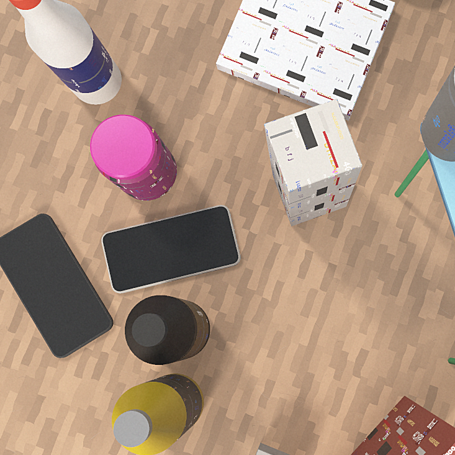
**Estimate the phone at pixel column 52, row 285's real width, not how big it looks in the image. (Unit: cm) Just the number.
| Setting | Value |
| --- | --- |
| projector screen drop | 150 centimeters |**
7.7

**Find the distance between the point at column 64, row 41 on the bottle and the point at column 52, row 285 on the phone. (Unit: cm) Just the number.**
27.5

